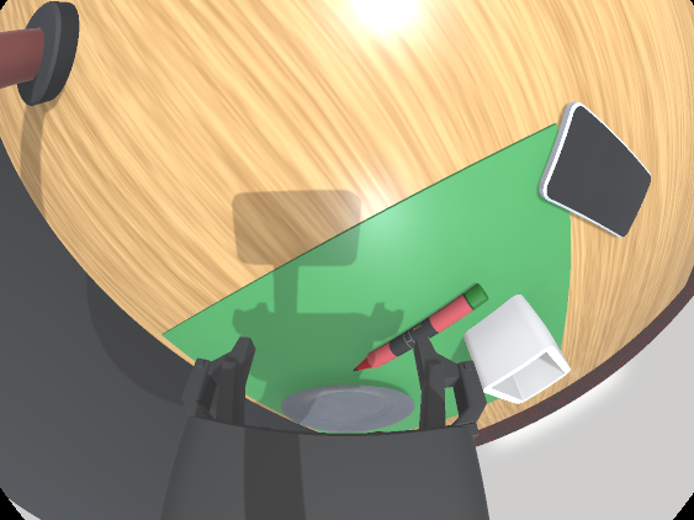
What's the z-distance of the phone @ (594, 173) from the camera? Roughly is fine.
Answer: roughly 12 centimetres
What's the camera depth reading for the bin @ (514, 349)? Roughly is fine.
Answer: roughly 17 centimetres
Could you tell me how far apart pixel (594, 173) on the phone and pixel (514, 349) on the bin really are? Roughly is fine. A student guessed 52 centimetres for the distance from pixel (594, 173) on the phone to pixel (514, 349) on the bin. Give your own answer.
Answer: roughly 15 centimetres
